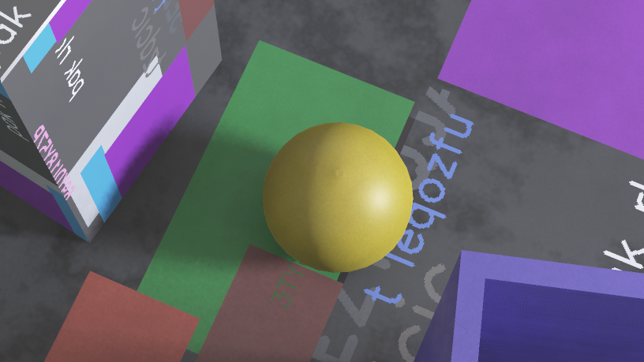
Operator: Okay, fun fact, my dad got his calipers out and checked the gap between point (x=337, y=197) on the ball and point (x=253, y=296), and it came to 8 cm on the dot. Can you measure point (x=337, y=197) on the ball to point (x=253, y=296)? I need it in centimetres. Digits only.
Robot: 8
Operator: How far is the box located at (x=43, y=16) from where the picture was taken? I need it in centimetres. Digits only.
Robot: 43.6
